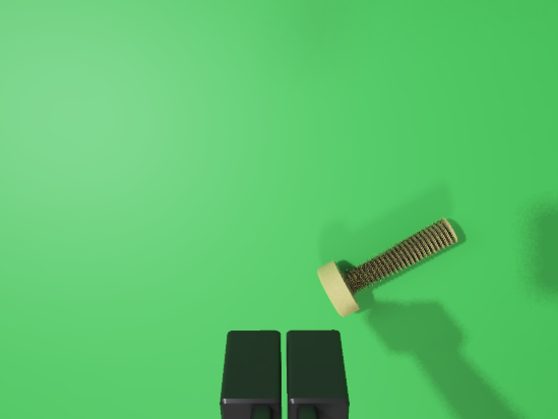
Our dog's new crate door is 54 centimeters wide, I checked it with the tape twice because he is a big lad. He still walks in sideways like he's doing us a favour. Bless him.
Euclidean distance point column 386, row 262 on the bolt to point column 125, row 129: 8 centimeters.
